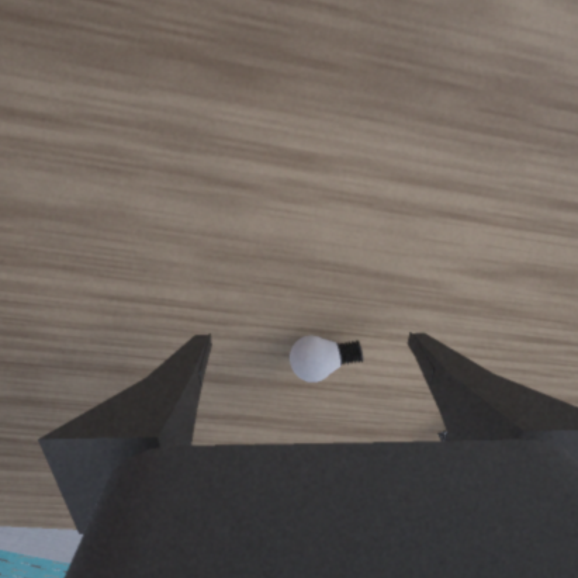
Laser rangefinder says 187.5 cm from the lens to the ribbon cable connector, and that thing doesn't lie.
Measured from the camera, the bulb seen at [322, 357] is 16 cm away.
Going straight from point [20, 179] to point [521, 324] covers 25.9 cm.
